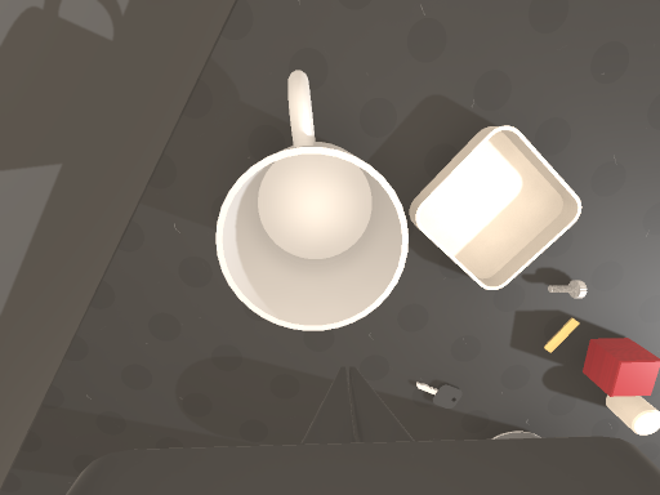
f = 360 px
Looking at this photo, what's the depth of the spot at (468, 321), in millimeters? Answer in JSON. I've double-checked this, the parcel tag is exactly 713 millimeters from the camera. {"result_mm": 301}
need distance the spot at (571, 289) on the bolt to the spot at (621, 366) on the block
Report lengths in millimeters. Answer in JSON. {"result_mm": 69}
